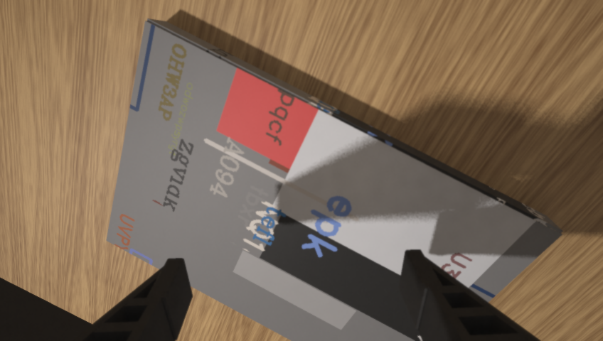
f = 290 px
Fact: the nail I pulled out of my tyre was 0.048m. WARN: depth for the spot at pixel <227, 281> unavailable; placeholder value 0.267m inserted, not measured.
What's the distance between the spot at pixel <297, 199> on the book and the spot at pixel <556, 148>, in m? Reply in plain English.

Somewhere around 0.1m.

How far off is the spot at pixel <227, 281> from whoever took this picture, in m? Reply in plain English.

Its depth is about 0.154m.

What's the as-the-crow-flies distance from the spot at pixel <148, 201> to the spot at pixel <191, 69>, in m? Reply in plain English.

~0.071m

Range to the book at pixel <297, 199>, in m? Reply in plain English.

0.126m from the camera.

